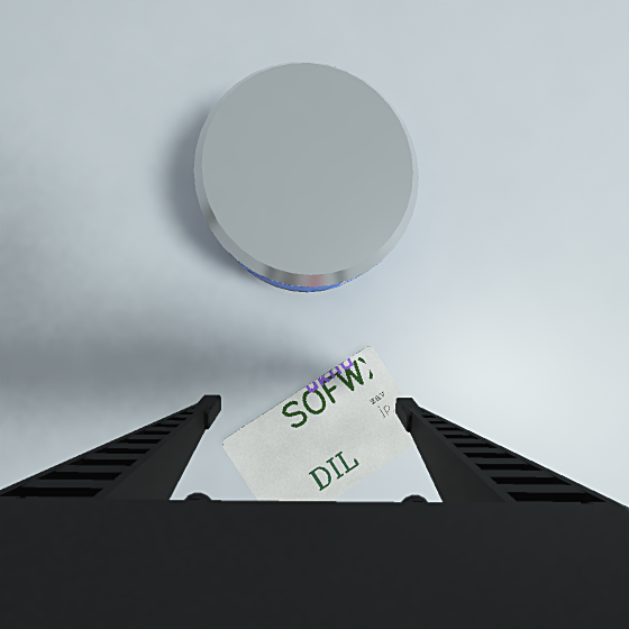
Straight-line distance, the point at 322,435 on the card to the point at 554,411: 0.12 m.
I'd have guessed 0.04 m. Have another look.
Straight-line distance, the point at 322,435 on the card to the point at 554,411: 0.12 m.
